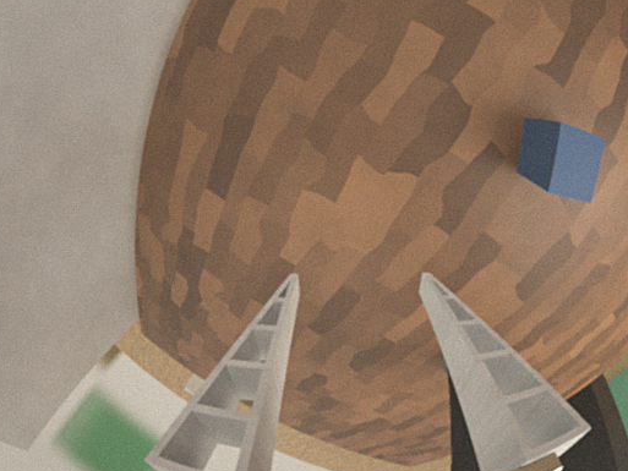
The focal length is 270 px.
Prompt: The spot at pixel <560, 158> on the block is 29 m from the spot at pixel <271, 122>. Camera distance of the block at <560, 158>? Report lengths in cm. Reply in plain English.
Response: 14.2 cm or so.

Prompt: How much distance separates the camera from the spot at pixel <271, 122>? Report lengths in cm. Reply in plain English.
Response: Around 28.1 cm.

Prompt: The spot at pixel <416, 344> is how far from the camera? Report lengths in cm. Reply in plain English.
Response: Estimated at 36.2 cm.

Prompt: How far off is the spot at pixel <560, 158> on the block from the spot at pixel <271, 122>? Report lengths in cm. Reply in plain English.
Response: I think there's been a mix-up: it looks like 29 cm, not 29 m.

